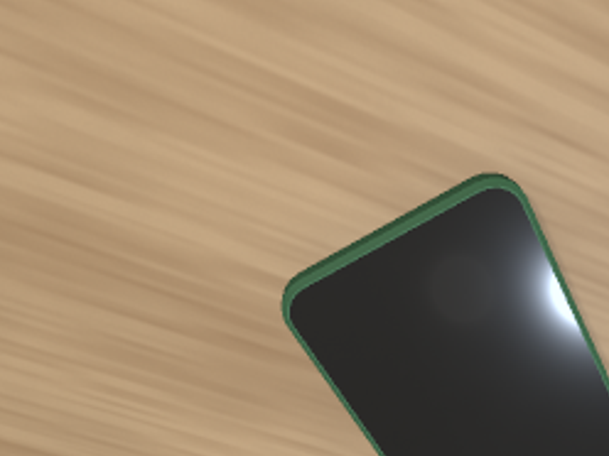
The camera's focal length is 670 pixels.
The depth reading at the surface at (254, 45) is 159 mm.
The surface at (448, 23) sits 156 mm from the camera.
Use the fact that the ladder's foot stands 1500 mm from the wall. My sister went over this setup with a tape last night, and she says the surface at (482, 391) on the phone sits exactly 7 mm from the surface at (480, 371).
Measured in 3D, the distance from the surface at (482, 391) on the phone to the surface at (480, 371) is 7 mm.
